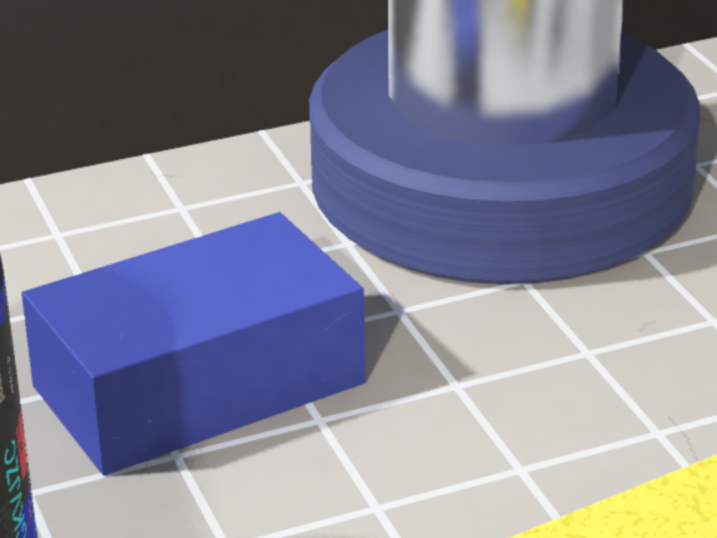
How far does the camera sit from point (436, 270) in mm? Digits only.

610

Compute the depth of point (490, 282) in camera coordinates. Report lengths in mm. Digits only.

611

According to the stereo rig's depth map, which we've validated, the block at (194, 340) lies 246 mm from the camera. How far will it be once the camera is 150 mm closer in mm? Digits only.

96

